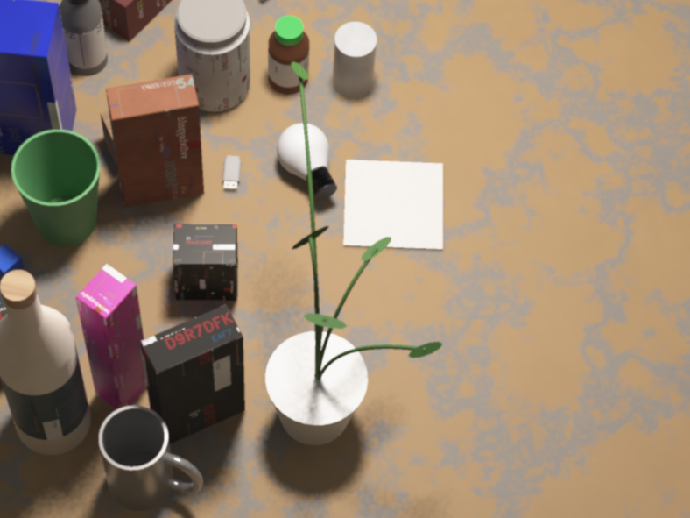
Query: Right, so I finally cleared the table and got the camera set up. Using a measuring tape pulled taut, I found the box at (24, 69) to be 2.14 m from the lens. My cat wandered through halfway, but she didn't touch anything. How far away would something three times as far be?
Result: Going by the figure you gave, it's 6.42 m.
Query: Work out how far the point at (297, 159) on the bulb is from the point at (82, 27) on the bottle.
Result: Going straight from the point at (297, 159) on the bulb to the point at (82, 27) on the bottle covers 0.32 m.
